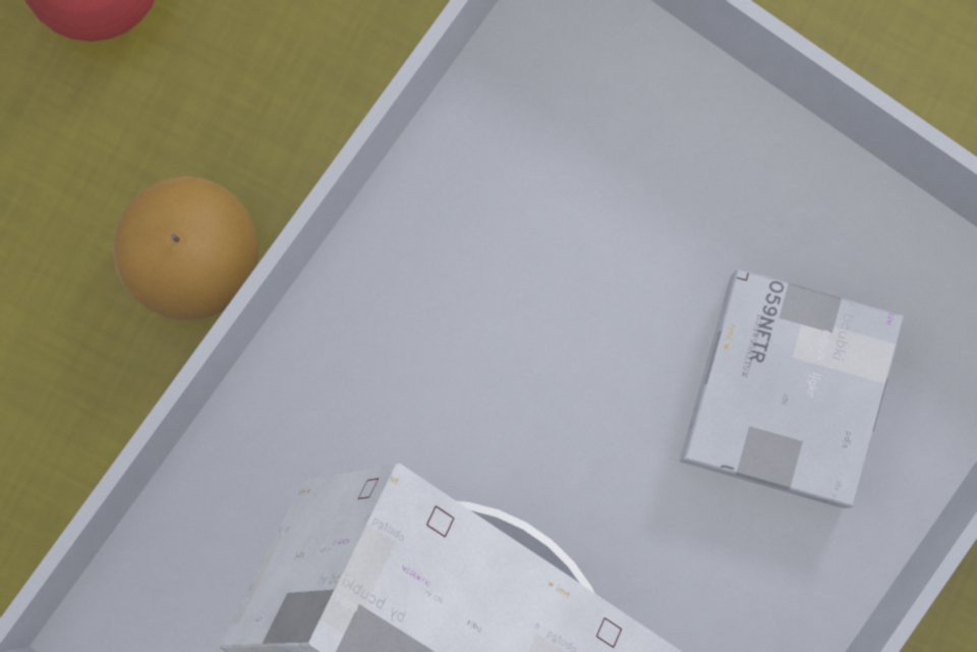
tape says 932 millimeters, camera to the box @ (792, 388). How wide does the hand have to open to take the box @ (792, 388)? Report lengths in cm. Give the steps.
Distance from the camera = 93.2 cm (your figure)
Endpoints: (705, 364), (878, 412)
Size in the image = √((878 - 705)² + (412 - 364)²) = 180 px
Focal length ≈ 2200 px
Actual size = distance from the camera × size in the image / focal length = 93.2 × 180 / 2200 = 7.6 cm
